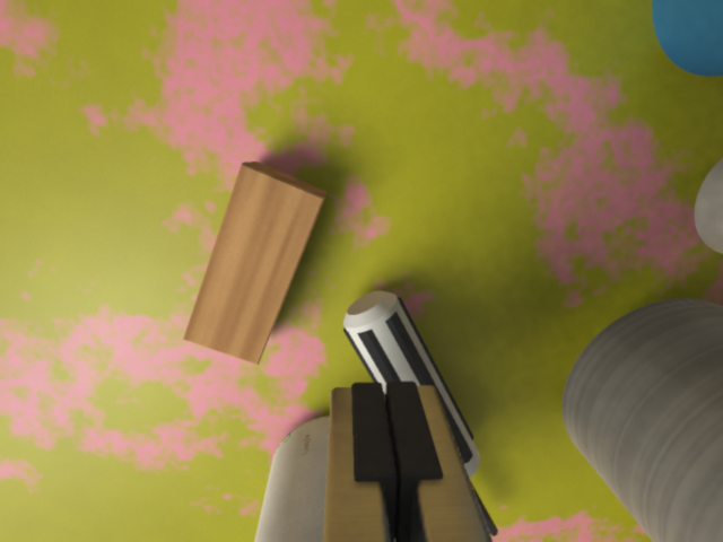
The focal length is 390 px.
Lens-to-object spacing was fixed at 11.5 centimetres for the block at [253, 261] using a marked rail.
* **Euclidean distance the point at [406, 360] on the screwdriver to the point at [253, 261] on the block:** 5.8 centimetres
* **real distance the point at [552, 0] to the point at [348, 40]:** 6.3 centimetres
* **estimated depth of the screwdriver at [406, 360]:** 12.7 centimetres
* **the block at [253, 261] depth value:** 11.5 centimetres
